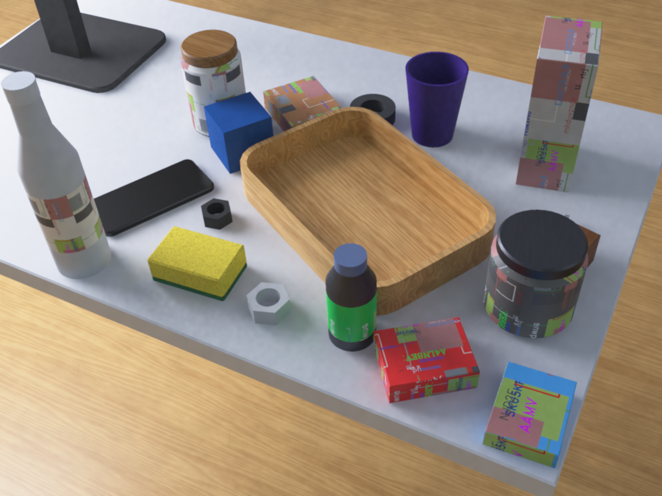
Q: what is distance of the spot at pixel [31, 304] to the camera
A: 1746 millimeters
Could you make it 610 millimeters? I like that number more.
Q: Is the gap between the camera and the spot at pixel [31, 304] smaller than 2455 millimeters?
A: yep
